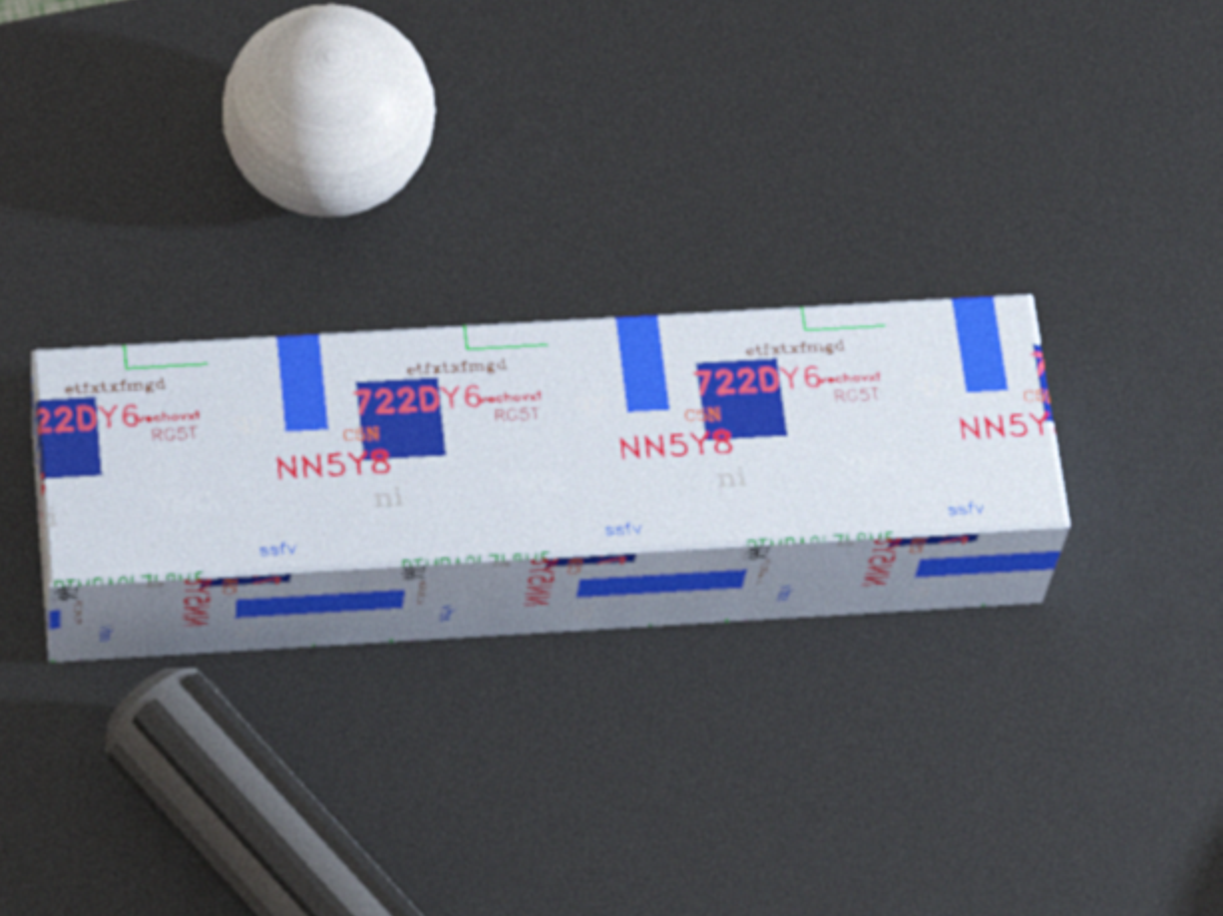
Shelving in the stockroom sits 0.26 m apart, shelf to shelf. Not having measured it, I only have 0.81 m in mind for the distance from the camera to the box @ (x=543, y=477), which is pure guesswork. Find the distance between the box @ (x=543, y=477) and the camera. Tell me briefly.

Looks like 1.003 m.

